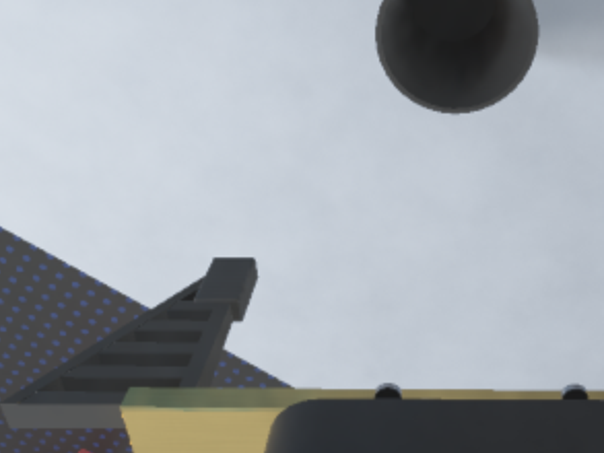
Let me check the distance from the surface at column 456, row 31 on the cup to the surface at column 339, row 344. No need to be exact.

approximately 27 cm

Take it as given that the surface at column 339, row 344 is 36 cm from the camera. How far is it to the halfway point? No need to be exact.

18 cm

